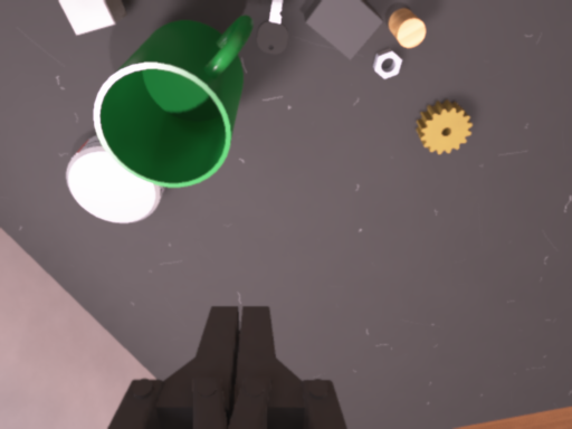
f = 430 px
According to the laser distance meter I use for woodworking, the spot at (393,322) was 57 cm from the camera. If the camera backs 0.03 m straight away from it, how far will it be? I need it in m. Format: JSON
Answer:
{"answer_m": 0.6}
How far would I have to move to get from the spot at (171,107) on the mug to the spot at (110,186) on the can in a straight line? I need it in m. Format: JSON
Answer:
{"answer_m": 0.093}
